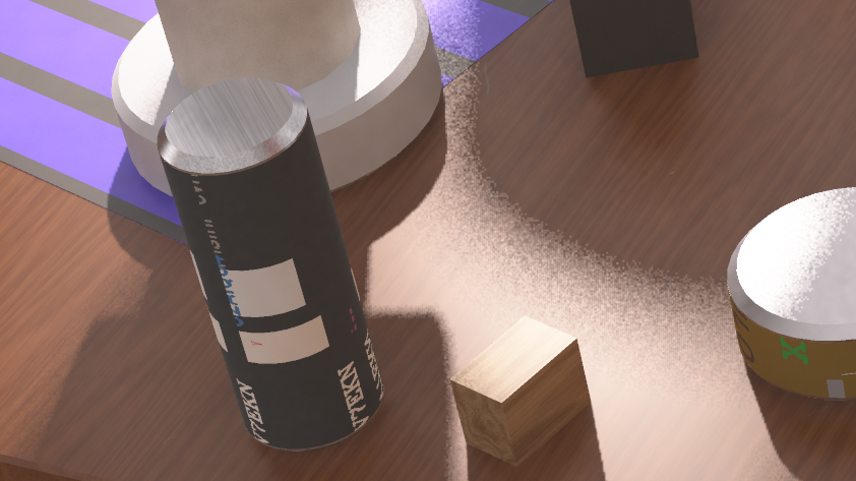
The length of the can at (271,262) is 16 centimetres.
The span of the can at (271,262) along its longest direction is 16 centimetres.
